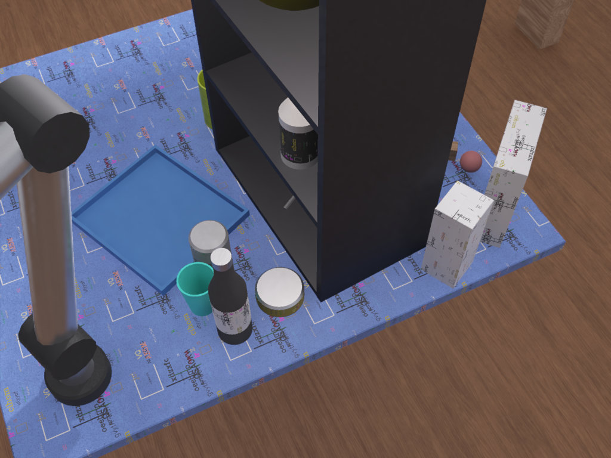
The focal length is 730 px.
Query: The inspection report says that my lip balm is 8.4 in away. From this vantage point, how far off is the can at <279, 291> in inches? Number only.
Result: 48.9
